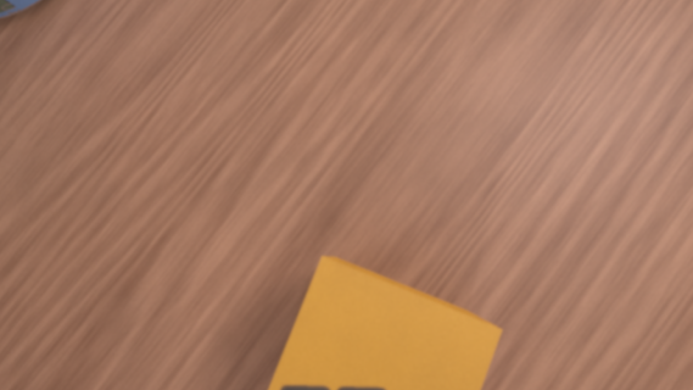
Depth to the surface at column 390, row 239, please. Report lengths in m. about 0.17 m
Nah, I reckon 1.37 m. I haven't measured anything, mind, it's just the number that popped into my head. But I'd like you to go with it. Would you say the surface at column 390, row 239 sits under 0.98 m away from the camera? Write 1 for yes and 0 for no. 1
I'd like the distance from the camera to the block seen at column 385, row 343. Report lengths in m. about 0.12 m
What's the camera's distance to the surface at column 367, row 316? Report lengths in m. about 0.12 m
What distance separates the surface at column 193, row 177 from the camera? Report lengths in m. about 0.17 m
